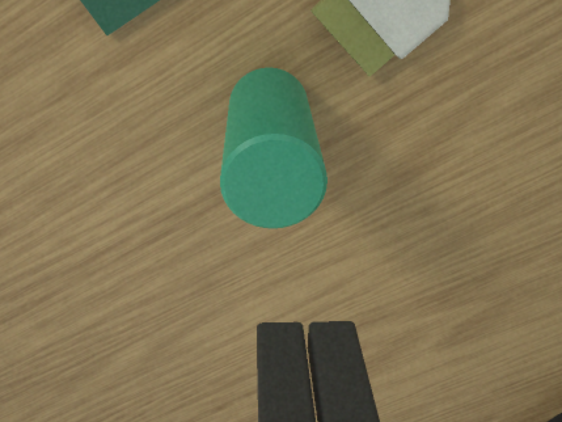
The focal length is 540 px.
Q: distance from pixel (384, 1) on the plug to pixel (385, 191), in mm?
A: 80
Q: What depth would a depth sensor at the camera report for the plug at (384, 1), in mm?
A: 182
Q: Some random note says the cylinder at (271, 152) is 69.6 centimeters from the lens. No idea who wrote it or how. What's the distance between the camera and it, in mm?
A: 146
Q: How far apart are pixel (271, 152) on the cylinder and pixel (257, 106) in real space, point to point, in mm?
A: 25
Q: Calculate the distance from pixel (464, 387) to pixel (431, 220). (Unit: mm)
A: 107
